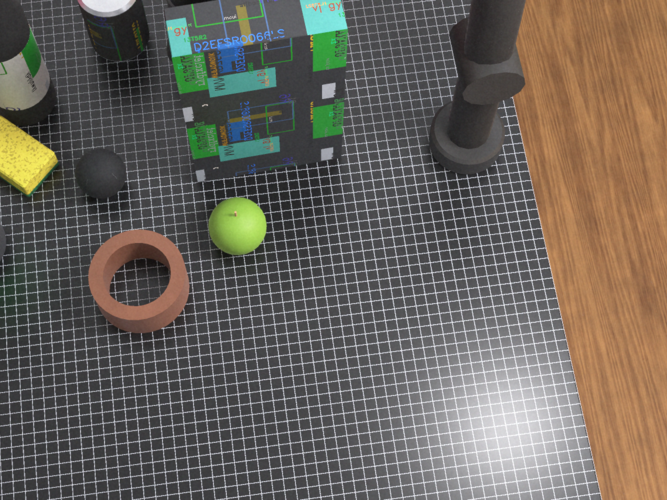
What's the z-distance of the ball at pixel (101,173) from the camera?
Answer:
1.4 metres
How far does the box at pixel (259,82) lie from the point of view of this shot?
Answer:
1.27 metres
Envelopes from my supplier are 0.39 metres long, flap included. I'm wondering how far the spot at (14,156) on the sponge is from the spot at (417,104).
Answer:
0.49 metres
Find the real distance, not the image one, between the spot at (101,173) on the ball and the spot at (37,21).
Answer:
0.27 metres
